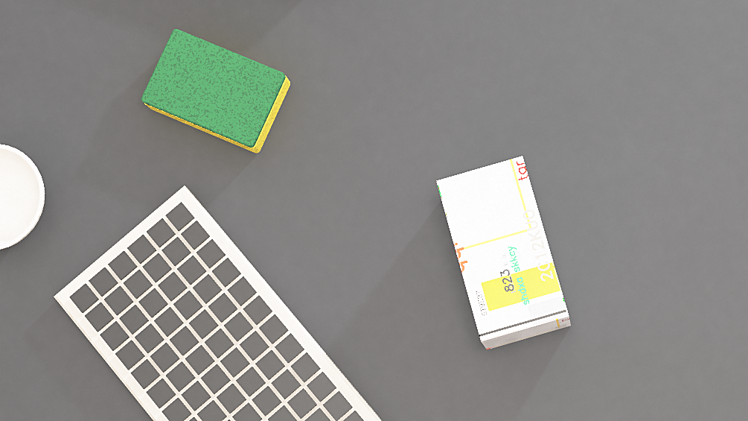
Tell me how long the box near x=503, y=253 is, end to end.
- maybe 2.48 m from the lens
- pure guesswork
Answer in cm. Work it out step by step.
Distance ≈ 140.3 cm
Opposite edges: (478, 168), (527, 338)
Span in pixels = √((527 - 478)² + (338 - 168)²) = 177 px
Focal length ≈ 1910 px
Physical span = distance × span in pixels / focal length = 140.3 × 177 / 1910 = 13.0 cm
